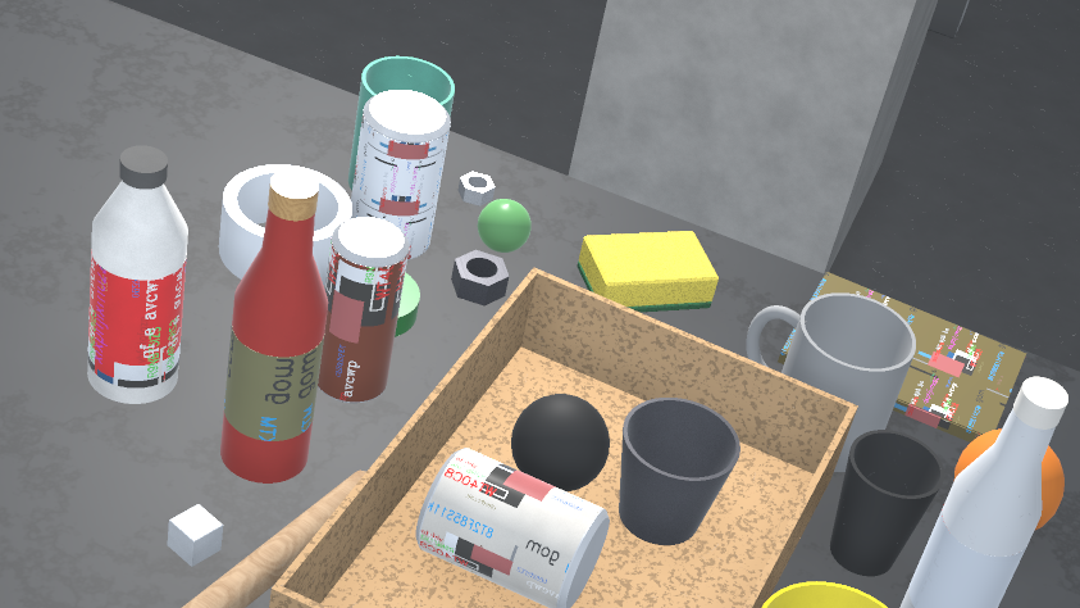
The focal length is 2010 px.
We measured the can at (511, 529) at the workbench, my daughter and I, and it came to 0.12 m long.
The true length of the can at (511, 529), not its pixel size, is 0.12 m.
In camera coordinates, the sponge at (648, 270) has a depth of 1.6 m.
